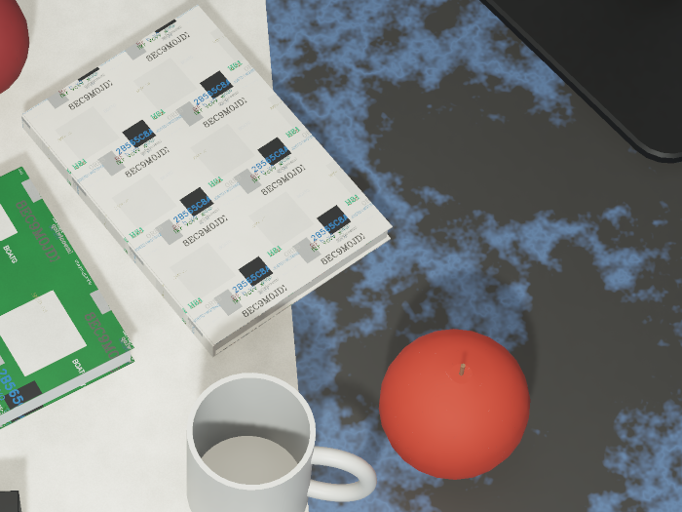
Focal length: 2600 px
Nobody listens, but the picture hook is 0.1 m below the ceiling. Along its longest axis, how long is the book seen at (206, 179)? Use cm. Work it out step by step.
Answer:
Distance from the camera ≈ 154.5 cm
Endpoints: (110, 59), (305, 295)
Size in pixels = √((305 - 110)² + (295 - 59)²) = 306 px
True size = distance from the camera · size in pixels / focal length = 154.5 · 306 / 2600 = 18.2 cm
